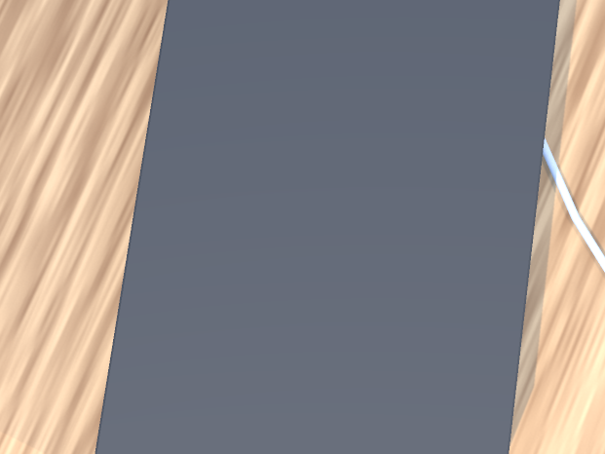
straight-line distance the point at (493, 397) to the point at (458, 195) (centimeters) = 7.1
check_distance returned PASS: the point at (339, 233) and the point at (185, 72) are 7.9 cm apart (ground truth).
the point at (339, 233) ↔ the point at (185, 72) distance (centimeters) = 7.9
